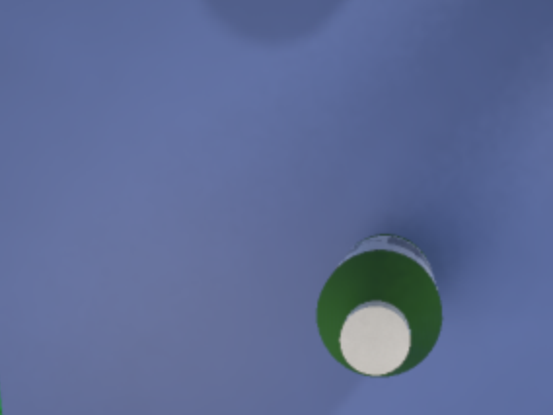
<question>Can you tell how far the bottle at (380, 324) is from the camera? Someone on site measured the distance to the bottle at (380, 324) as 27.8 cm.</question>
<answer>The depth is 27.8 cm.</answer>
